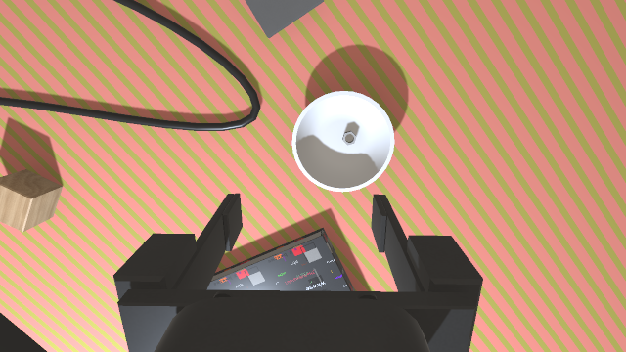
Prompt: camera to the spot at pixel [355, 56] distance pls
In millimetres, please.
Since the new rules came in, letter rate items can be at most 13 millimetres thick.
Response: 255 millimetres

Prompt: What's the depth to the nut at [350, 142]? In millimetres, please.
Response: 265 millimetres

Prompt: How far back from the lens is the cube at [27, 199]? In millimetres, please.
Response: 262 millimetres

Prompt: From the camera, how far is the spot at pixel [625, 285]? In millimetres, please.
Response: 299 millimetres

